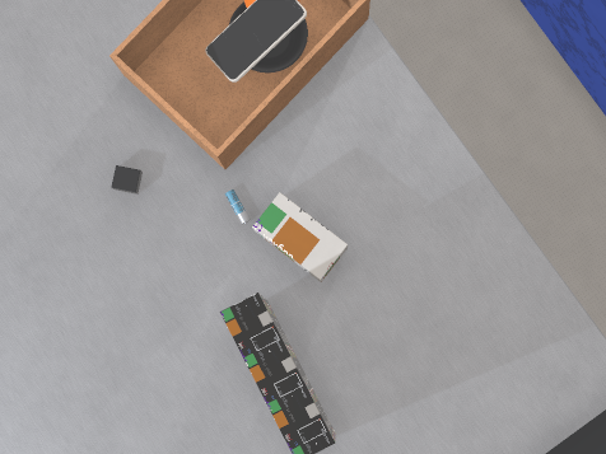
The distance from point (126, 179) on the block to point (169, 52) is 0.2 m.
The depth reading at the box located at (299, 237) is 2.52 m.
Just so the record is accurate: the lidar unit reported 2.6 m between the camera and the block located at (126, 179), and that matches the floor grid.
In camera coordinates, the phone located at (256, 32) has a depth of 2.51 m.
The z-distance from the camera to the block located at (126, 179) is 2.6 m.
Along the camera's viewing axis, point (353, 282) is 2.61 m out.
